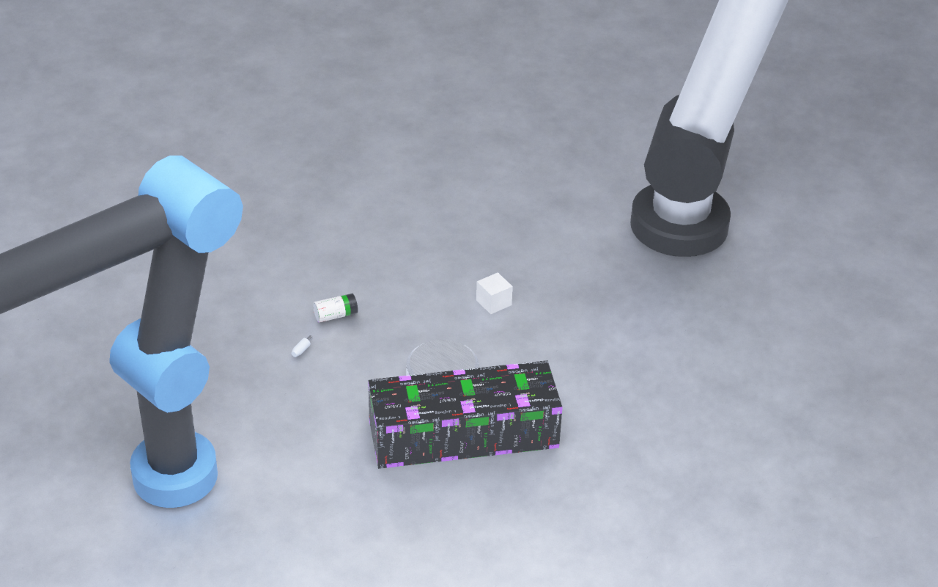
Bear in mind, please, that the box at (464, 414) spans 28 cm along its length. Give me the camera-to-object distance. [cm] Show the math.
True span ≈ 28.0 cm (from the question)
Edge pixels: (370, 424), (560, 402)
Apparent span = √((560 - 370)² + (424 - 402)²) = 191 px
Focal length ≈ 1590 px
Depth = focal length · true span / apparent span = 1590 · 28.0 / 191 = 233.1 cm
